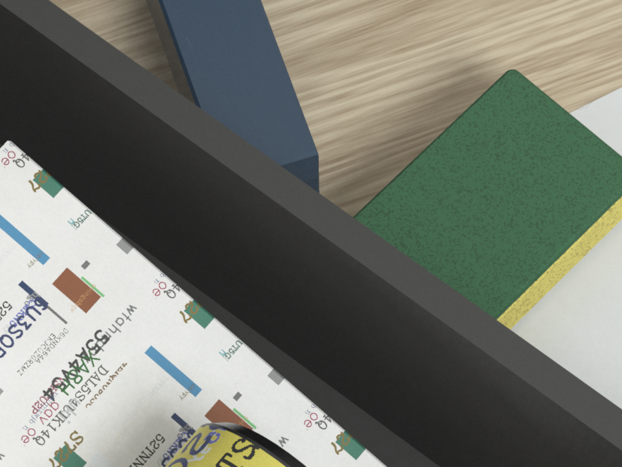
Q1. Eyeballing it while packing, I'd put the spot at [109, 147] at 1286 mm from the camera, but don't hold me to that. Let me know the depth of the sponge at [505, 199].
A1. 1014 mm.

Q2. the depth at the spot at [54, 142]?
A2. 1013 mm.

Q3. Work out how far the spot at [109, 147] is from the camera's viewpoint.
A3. 979 mm.

